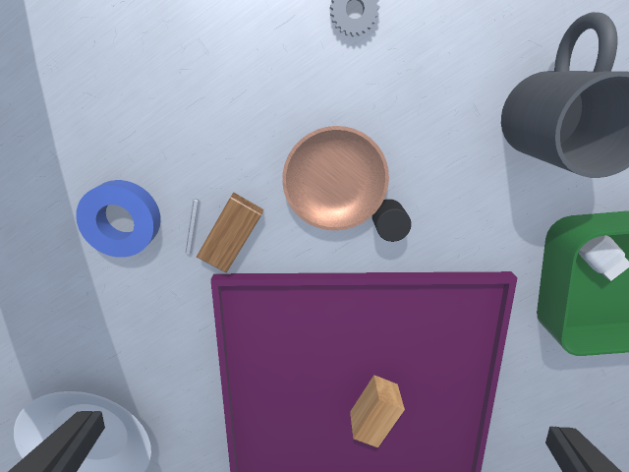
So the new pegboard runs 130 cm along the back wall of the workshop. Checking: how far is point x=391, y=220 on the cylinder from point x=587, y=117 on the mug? about 17.6 cm
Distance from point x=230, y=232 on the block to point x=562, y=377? about 37.9 cm
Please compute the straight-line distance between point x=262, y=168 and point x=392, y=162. about 11.2 cm
